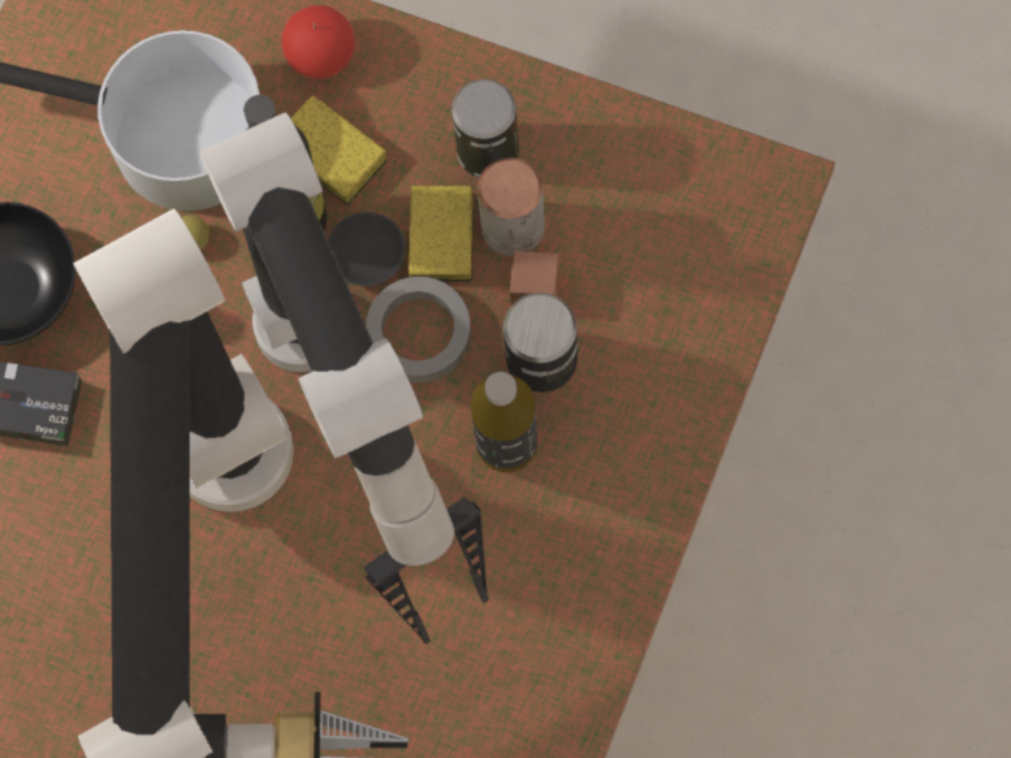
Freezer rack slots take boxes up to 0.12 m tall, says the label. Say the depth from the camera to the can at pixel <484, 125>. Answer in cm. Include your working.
Physical span ≈ 6.5 cm
Edges: (454, 131), (517, 123)
Span in the image = √((517 - 454)² + (131 - 123)²) = 64 px
Focal length ≈ 2820 px
Depth = focal length · physical span / span in the image = 2820 · 6.5 / 64 = 286.4 cm
